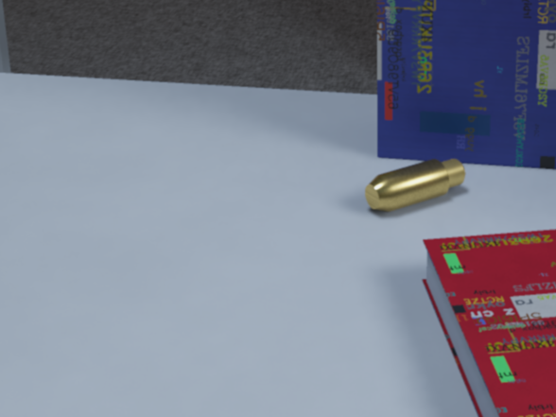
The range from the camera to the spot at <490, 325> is 22.1 in.
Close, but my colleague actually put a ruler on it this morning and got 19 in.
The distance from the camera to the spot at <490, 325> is 19 in.
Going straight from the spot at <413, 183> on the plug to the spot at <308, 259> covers 2.5 in.
